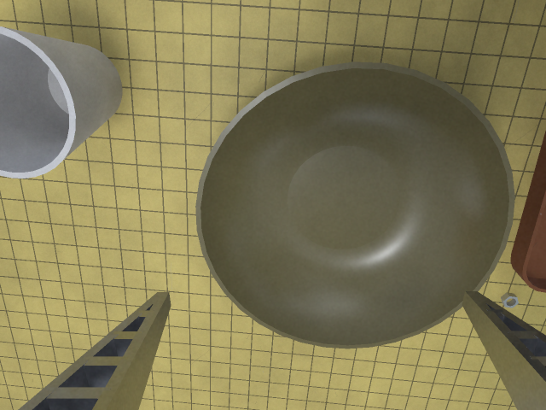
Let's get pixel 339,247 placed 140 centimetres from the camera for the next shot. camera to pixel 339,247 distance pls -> 28.8 centimetres
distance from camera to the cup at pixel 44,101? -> 25.1 centimetres
